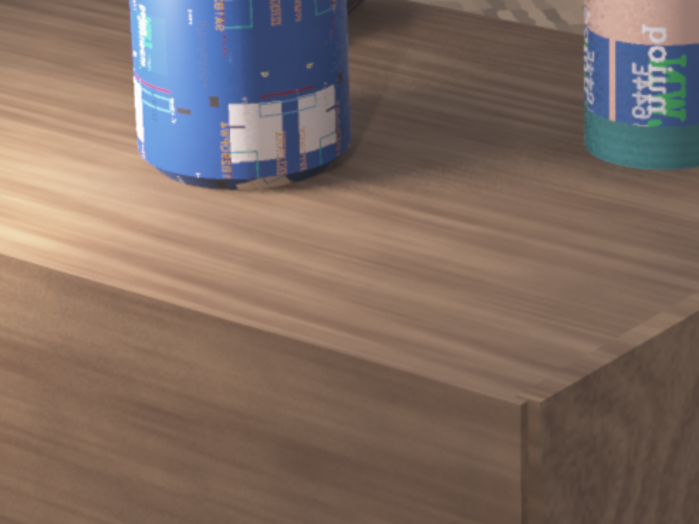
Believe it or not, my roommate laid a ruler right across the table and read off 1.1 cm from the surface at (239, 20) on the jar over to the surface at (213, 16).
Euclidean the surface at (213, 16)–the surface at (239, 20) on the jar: 1.1 cm
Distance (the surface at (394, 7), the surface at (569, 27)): 555.3 cm
